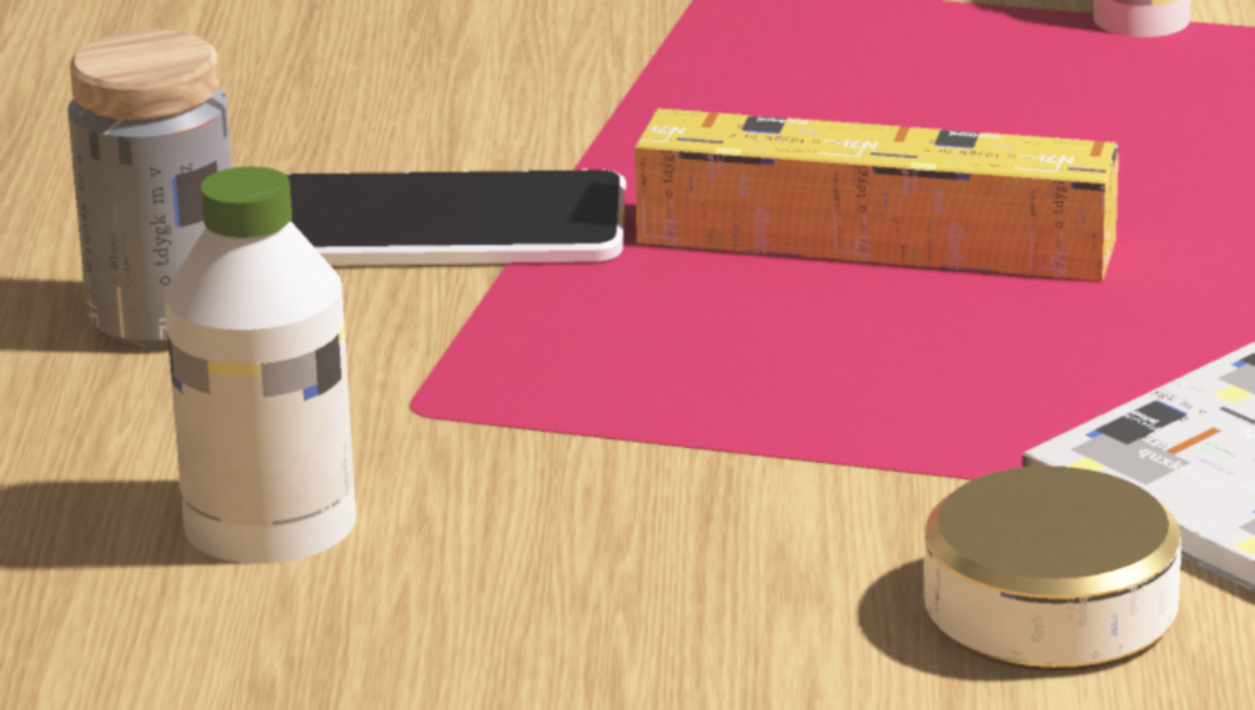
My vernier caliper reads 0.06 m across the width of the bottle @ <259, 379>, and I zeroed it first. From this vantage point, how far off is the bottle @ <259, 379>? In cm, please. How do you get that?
Real size = 6.0 cm (as stated)
Edge pixels: (171, 370), (345, 358)
Size in the image = sqrt((345 - 171)^2 + (370 - 358)^2) = 174 px
Focal length: about 4210 px
Depth = focal length * real size / size in the image = 4210 * 6.0 / 174 = 145.2 cm
